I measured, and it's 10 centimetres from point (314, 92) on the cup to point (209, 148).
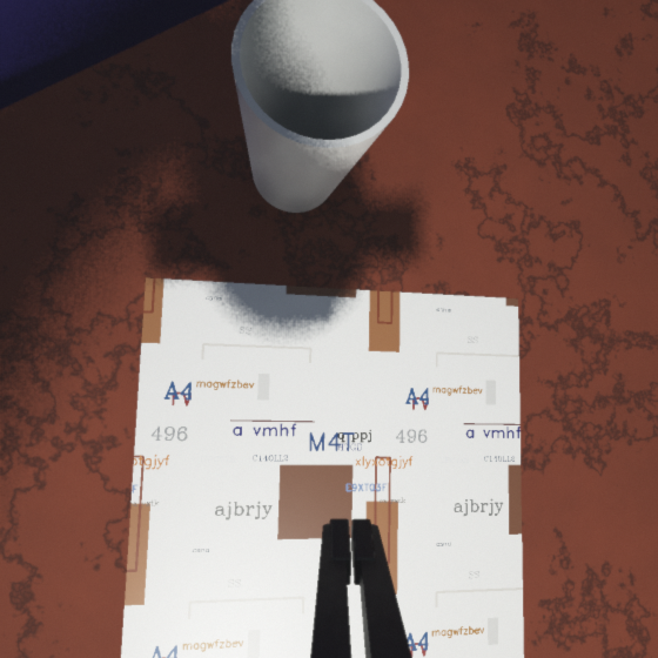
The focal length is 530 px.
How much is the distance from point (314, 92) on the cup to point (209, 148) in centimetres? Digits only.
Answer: 10
